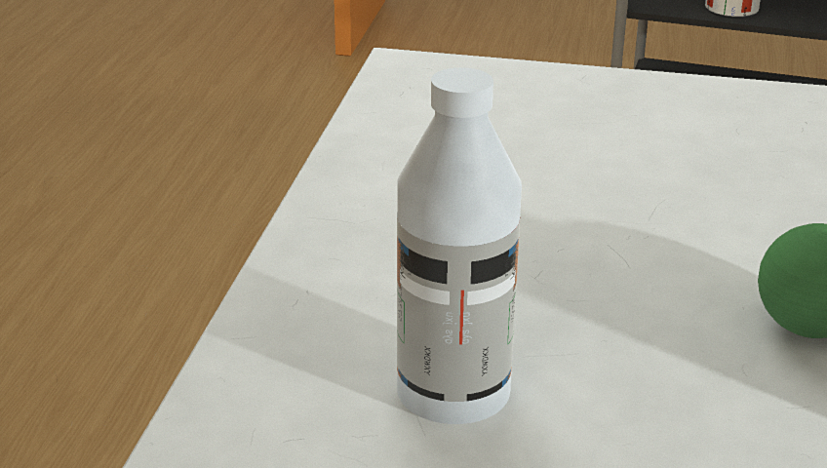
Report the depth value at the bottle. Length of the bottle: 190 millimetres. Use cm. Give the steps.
True size = 19.0 cm, as given
Edge pixels: (459, 67), (459, 423)
Size in pixels = 423 - 67 = 356 px
Focal length: about 1310 px
Depth = focal length * true size / size in pixels = 1310 * 19.0 / 356 = 69.9 cm
